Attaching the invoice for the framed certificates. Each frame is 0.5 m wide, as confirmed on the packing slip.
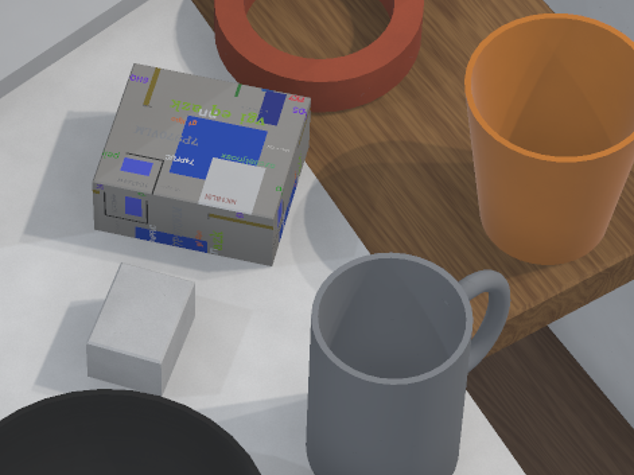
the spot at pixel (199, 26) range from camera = 1.73 m
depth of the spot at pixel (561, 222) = 1.61 m
